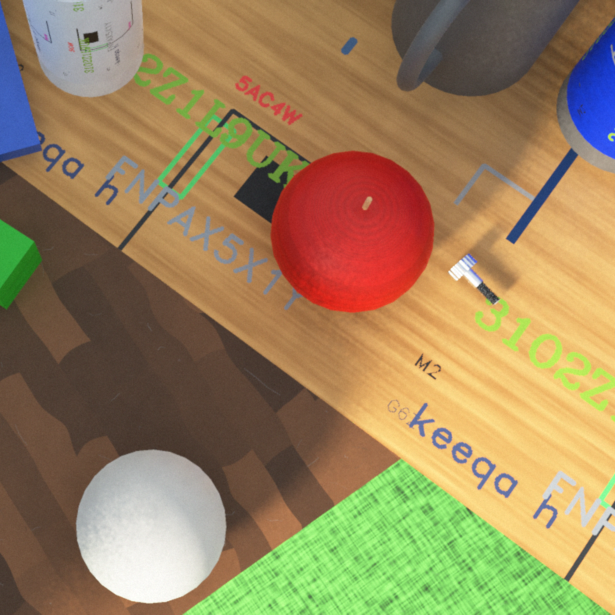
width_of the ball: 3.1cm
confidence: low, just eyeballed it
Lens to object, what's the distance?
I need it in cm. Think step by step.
Actual size ≈ 6.4 cm
Endpoints: (97, 473), (204, 579)
Size in pixels = √((204 − 97)² + (579 − 473)²) = 151 px
Focal length ≈ 1020 px
Depth = focal length × actual size ÷ size in pixels = 1020 × 6.4 ÷ 151 = 43.2 cm
